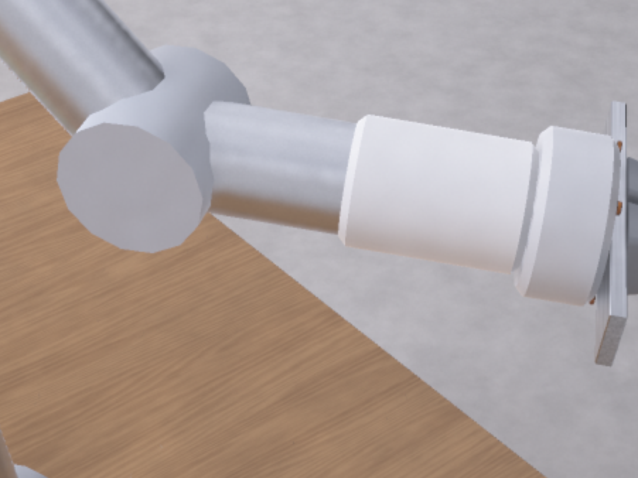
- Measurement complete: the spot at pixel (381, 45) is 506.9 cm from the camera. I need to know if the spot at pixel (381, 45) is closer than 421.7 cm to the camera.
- no
